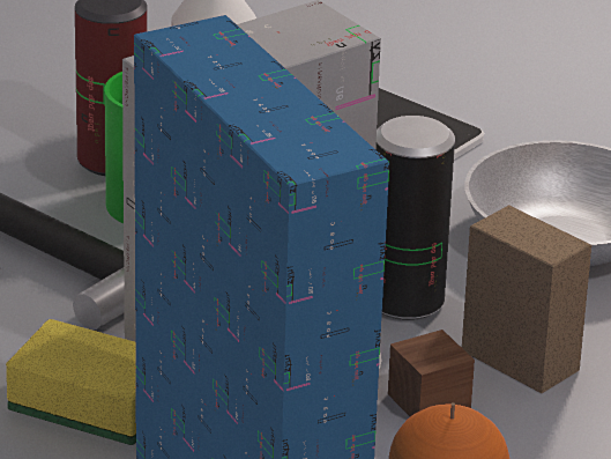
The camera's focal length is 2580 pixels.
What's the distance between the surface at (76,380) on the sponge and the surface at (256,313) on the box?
0.27 metres
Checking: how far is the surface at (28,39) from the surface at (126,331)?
0.46 metres
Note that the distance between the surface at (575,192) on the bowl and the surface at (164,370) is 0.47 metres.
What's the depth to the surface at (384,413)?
1.68 metres
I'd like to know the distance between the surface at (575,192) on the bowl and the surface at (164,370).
0.47 metres
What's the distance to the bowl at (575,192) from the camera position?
1.9 metres
